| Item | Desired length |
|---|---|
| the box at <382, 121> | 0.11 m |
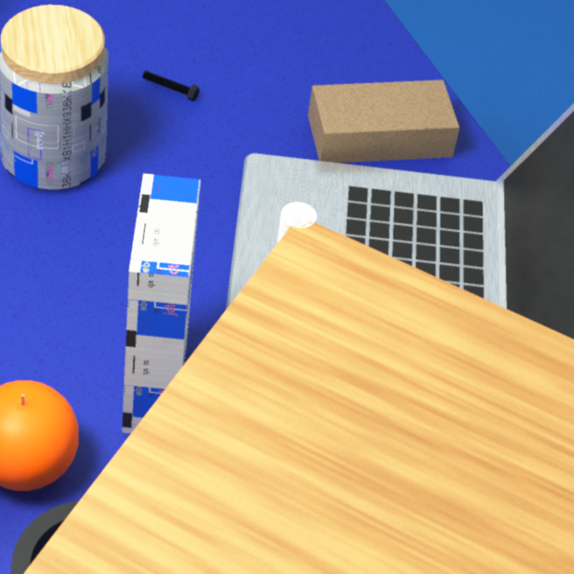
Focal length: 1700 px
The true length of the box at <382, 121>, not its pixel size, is 0.12 m.
